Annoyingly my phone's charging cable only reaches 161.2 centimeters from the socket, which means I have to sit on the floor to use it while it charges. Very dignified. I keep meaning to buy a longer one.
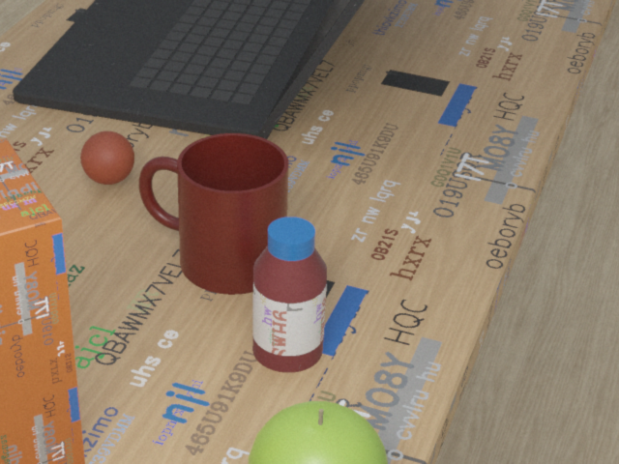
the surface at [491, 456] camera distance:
170.5 centimeters
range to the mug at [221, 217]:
86.8 centimeters
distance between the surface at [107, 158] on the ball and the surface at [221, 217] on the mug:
16.1 centimeters
